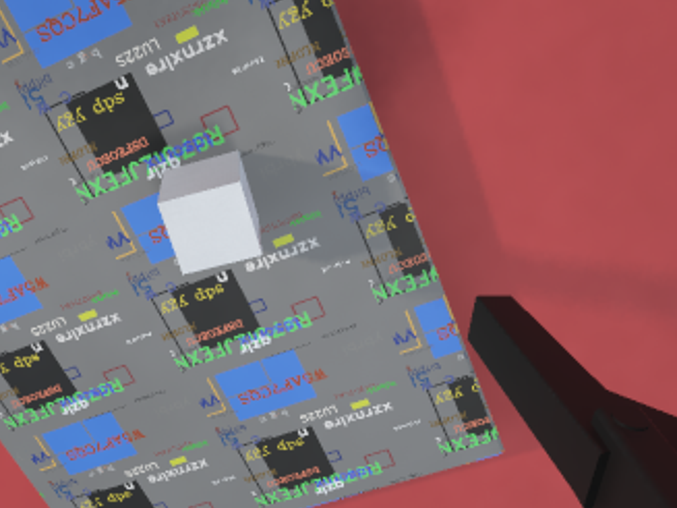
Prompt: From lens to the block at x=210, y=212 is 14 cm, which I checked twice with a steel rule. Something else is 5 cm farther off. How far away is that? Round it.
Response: 19 cm

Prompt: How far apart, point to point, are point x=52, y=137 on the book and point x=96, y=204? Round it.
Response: about 2 cm

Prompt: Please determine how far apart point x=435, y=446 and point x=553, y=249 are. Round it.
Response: about 6 cm

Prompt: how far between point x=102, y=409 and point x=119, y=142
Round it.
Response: about 8 cm

